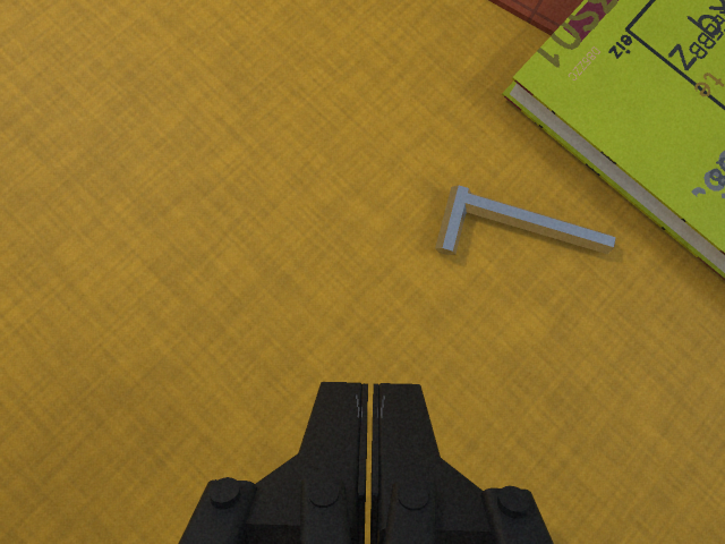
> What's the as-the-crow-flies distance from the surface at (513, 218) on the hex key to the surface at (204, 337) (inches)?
That's roughly 4.1 in.
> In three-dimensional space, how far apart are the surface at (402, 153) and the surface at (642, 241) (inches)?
The distance is about 3.4 in.
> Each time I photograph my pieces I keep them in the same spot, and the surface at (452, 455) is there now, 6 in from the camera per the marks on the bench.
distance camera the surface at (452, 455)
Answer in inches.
The camera is 6 in from the surface at (452, 455).
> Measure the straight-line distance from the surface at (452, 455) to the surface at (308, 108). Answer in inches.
It comes to 4.8 in.
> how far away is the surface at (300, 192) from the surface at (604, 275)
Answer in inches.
It comes to 4.1 in.
